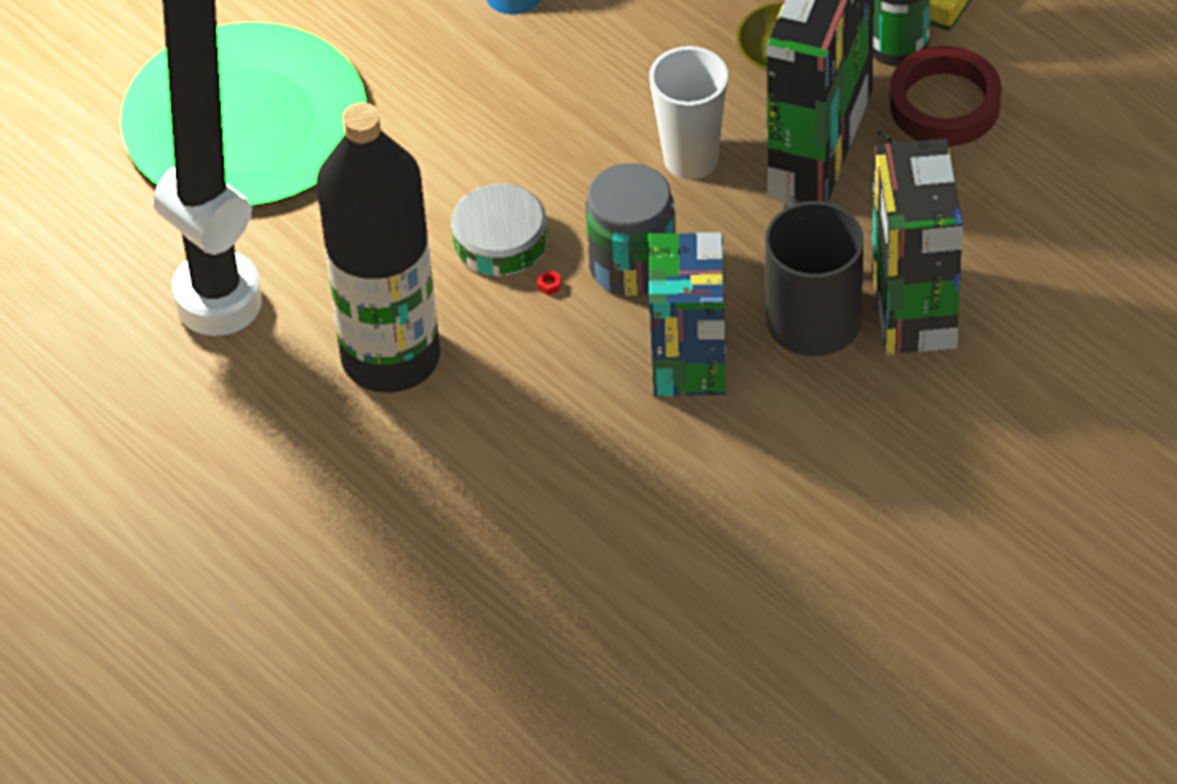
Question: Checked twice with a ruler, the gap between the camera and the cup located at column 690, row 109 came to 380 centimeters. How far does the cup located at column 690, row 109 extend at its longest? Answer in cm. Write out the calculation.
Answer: Distance from the camera = 380.0 cm (given)
Edge pixels: (688, 47), (688, 178)
Size in the image = 178 − 47 = 131 px
Focal length ≈ 4240 px
True size = distance from the camera × size in the image ÷ focal length = 380.0 × 131 ÷ 4240 = 11.7 cm
